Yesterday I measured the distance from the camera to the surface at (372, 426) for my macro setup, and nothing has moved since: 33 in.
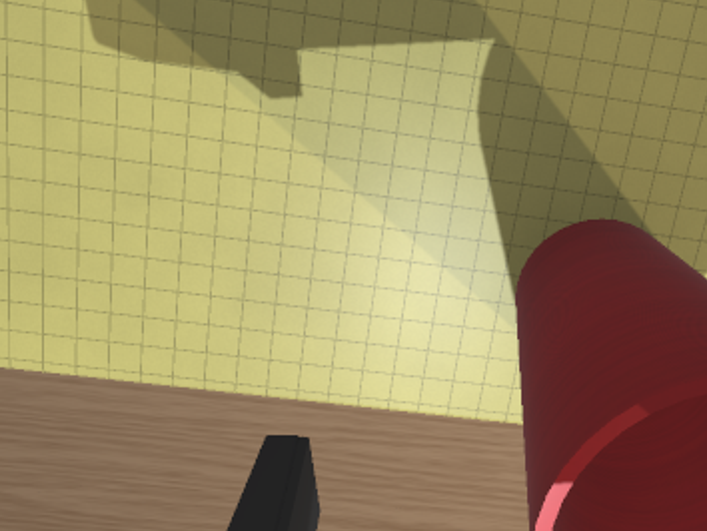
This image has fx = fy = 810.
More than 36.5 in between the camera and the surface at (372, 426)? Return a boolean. false
